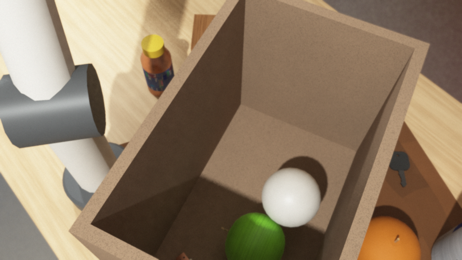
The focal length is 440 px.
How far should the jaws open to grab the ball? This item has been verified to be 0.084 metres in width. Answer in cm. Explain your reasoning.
Real size ≈ 8.4 cm (from the question)
So the width is 8.4 cm.
